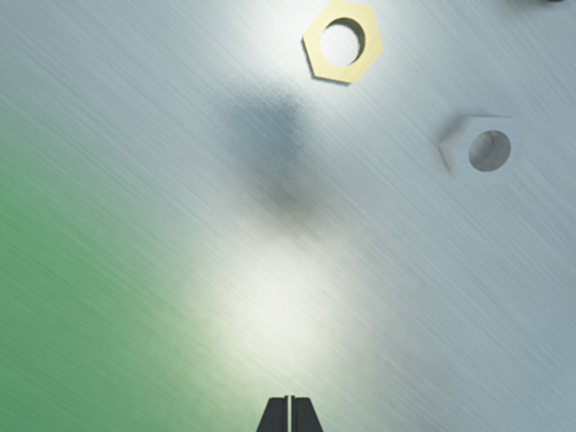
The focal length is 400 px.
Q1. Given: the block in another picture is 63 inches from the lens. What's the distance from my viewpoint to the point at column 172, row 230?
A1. Approx. 7.1 inches

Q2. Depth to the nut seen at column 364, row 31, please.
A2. Approx. 5.5 inches

